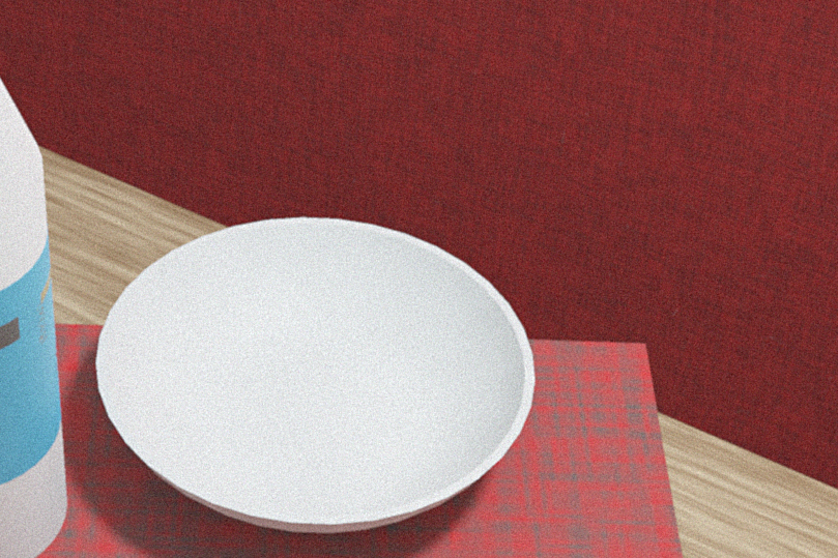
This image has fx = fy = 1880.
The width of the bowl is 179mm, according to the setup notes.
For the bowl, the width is 179mm.
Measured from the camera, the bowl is 826mm away.
